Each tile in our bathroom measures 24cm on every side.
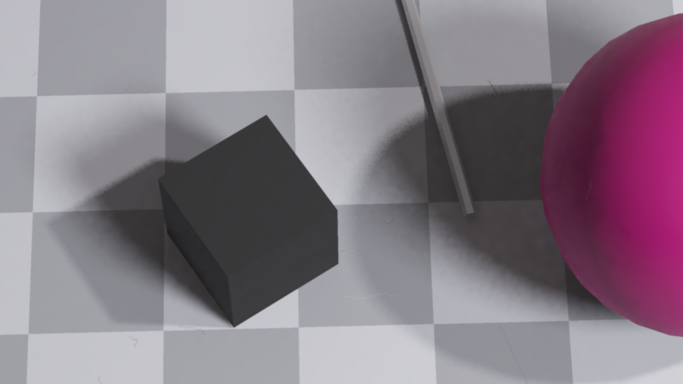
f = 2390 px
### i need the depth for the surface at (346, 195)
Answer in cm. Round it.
58

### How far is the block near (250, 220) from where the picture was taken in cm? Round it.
54

